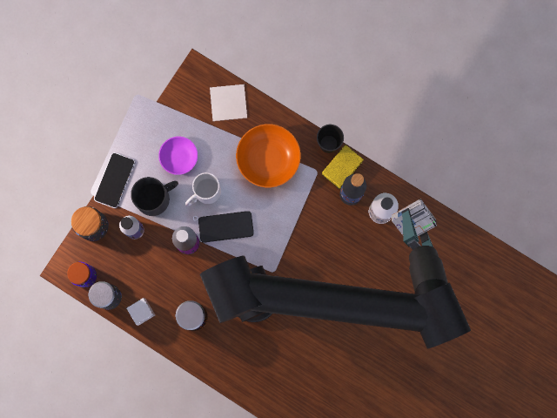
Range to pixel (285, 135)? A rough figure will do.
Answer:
2.7 m
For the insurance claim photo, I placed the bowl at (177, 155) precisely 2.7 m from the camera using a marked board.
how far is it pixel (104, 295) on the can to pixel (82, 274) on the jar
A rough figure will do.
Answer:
0.1 m
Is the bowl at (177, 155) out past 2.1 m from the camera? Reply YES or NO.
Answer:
YES
